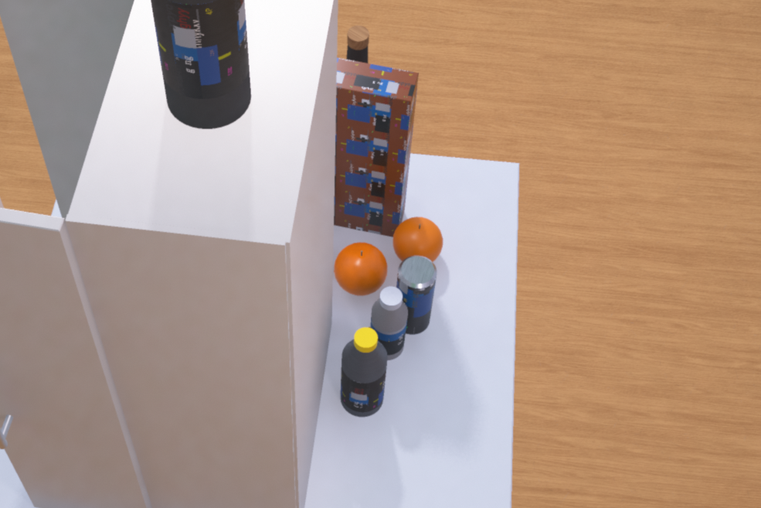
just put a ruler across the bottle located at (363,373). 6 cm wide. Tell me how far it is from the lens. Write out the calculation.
Real size = 6.0 cm (from the question)
Opposite edges: (341, 371), (385, 373)
Size in pixels = √((385 - 341)² + (373 - 371)²) = 44 px
Focal length ≈ 1190 px
Distance = focal length × real size / size in pixels = 1190 × 6.0 / 44 = 162.3 cm
